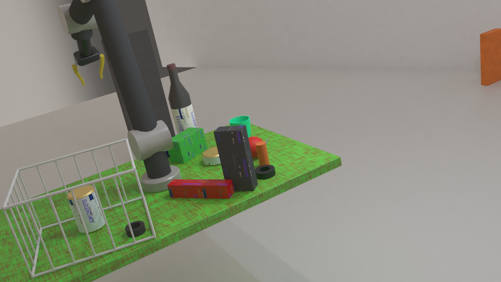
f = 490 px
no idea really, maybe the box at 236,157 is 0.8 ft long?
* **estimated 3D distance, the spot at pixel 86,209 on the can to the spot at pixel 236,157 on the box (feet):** 1.4
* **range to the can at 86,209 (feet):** 4.2
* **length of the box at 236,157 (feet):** 0.6
